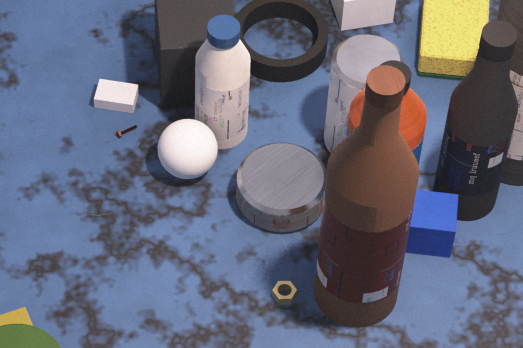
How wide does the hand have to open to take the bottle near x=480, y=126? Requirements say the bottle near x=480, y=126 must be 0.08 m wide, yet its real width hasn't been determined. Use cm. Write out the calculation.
Depth: about 155.3 cm
Opposite edges: (448, 112), (513, 128)
Size in the image = sqrt((513 - 448)^2 + (128 - 112)^2) = 67 px
Focal length: about 1760 px
Real size = depth * size in the image / focal length = 155.3 * 67 / 1760 = 5.9 cm
